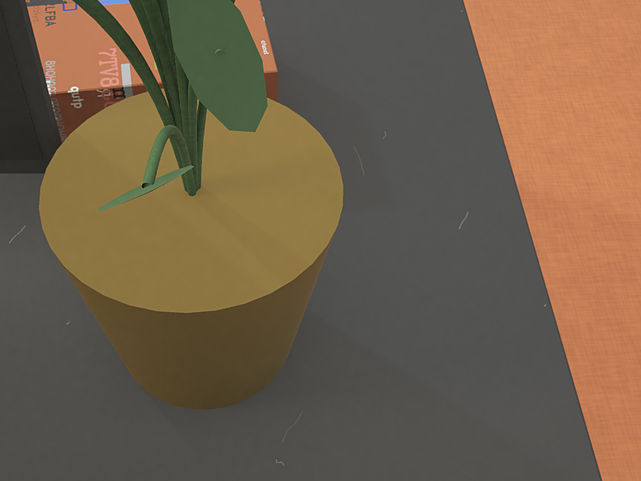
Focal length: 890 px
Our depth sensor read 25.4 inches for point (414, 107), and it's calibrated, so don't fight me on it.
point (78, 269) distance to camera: 15.1 inches.
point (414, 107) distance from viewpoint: 25.4 inches.
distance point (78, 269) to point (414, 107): 13.1 inches.
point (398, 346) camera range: 20.4 inches.
